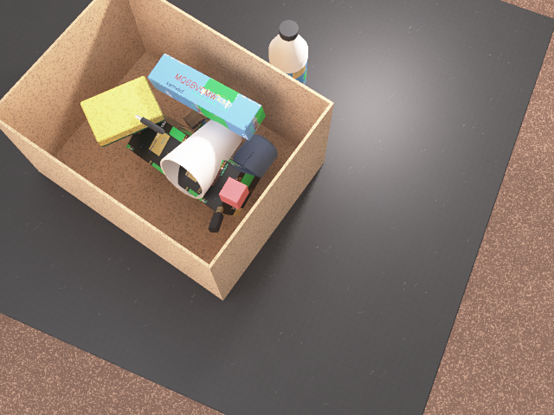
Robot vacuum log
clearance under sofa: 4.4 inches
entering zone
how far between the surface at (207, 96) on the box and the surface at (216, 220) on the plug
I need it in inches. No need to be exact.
About 7 inches apart.
